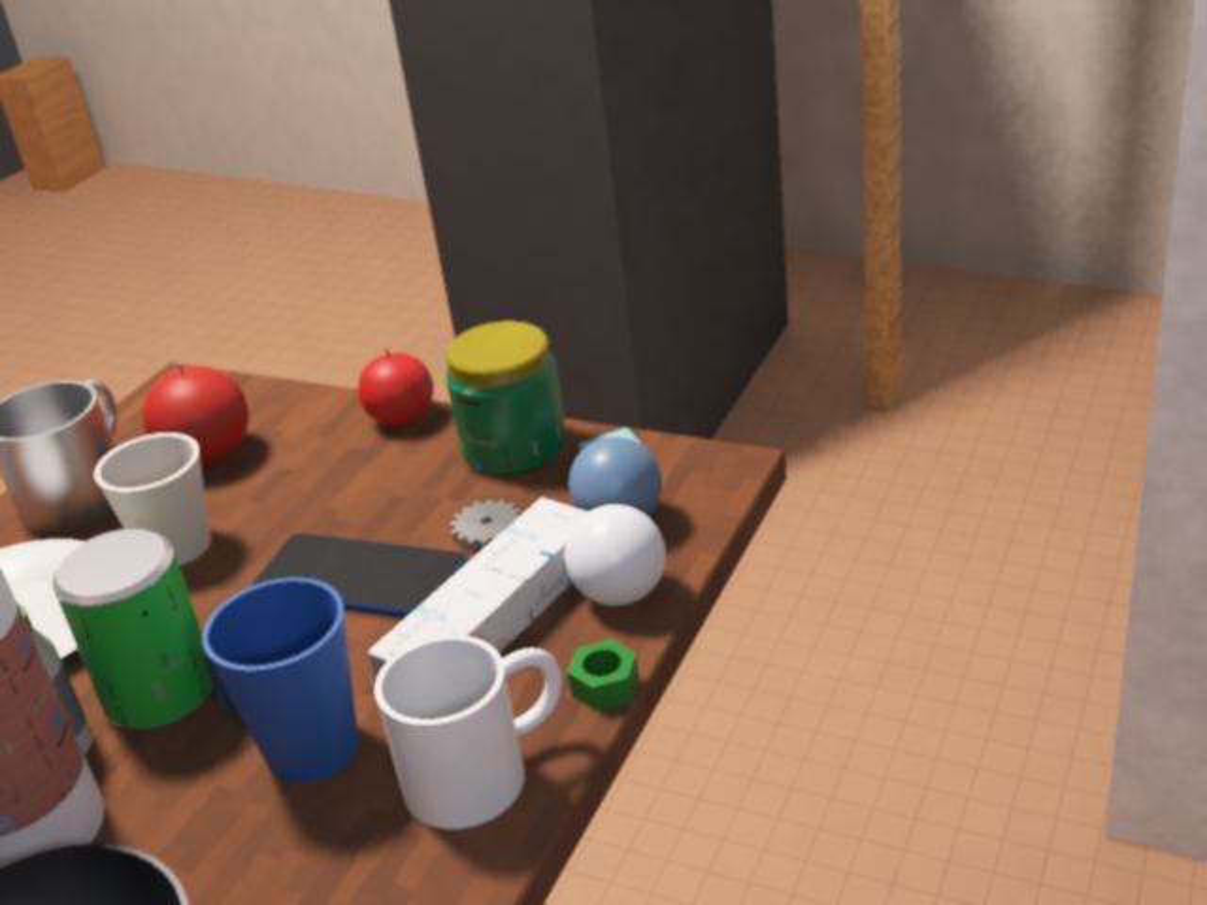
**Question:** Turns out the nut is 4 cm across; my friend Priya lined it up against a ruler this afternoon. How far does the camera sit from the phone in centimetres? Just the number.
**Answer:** 97.9

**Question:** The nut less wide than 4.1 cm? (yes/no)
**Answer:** yes

